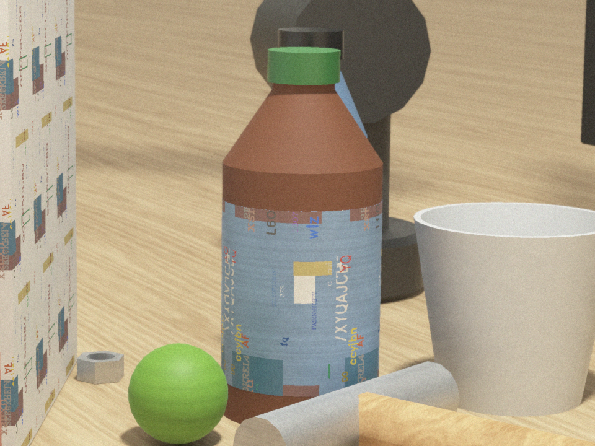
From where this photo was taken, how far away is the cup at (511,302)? about 747 millimetres
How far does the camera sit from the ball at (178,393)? about 699 millimetres
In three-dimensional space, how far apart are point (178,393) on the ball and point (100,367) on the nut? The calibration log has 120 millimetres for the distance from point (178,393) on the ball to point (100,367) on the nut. 120 millimetres
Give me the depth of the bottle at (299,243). about 757 millimetres
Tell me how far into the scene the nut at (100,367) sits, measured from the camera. about 843 millimetres
